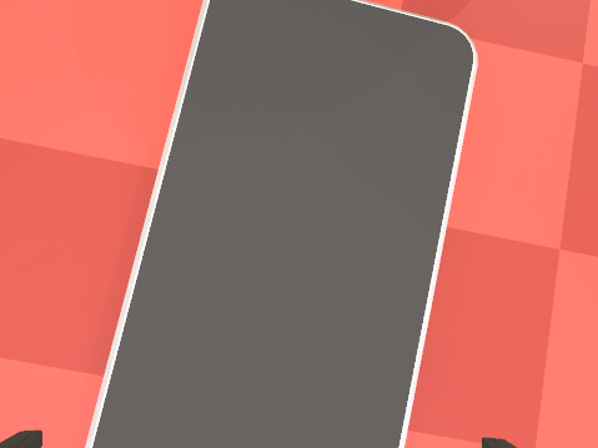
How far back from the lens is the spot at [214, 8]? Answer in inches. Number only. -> 5.3
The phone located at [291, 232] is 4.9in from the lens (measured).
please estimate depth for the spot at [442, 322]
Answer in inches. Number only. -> 5.3
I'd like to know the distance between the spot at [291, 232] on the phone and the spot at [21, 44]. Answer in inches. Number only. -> 3.4
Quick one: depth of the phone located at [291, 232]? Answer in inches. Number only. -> 4.9
